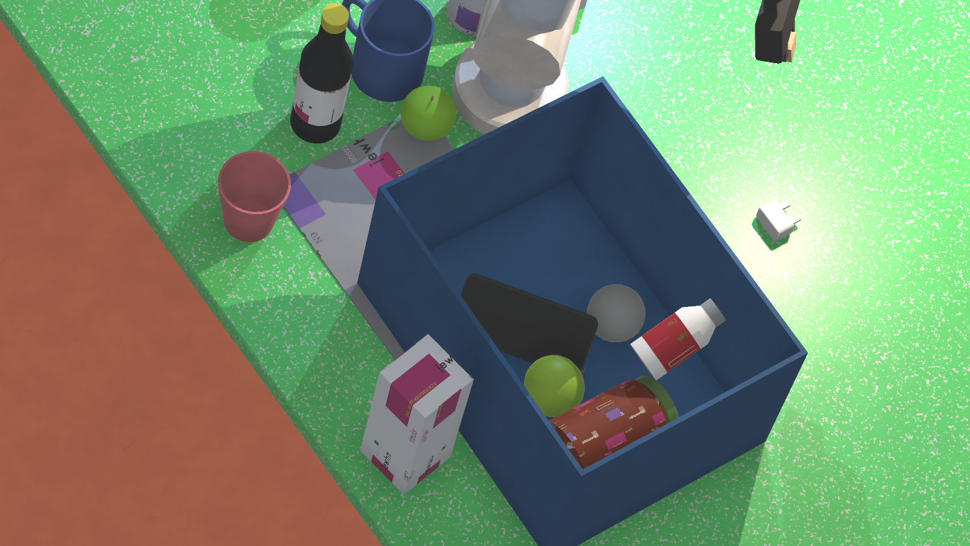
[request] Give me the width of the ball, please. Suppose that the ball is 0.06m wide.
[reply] 0.06m.
